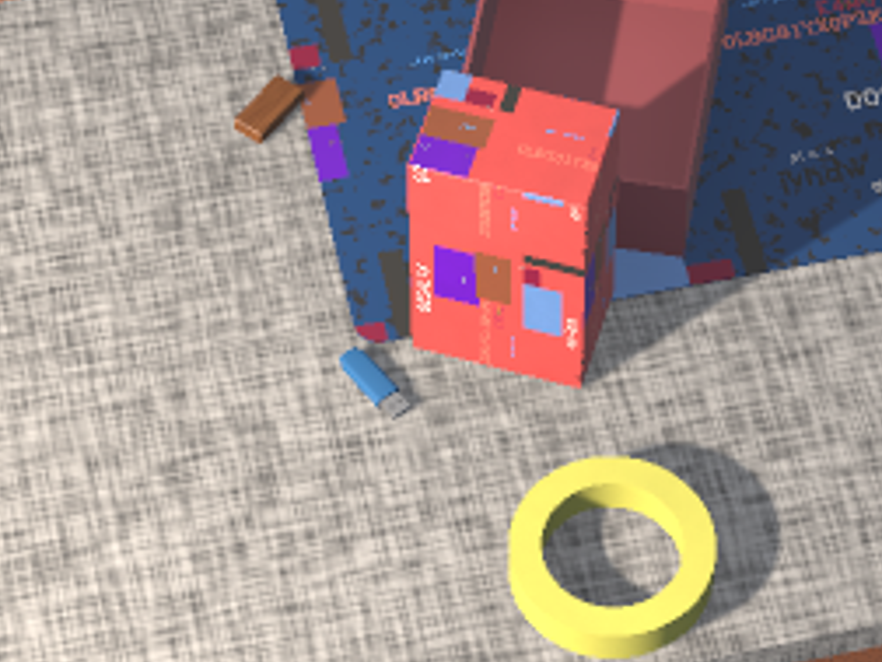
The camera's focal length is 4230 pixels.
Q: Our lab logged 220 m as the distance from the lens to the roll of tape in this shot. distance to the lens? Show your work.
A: 220 m can't be right, so I'll go by the picture.
Physical size ≈ 10.9 cm
Edge pixels: (509, 556), (715, 556)
Apparent size = 715 − 509 = 206 px
Distance from the camera = focal length × physical size / apparent size = 4230 × 10.9 / 206 = 223.8 cm
